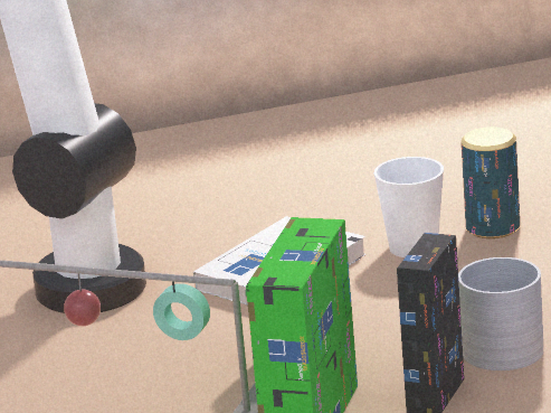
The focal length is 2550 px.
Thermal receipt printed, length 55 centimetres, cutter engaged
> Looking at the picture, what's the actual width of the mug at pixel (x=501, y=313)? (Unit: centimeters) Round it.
9 centimetres, roughly.
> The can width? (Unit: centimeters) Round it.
About 6 centimetres across.
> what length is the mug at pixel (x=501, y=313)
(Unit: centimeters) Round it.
Maybe 13 centimetres.
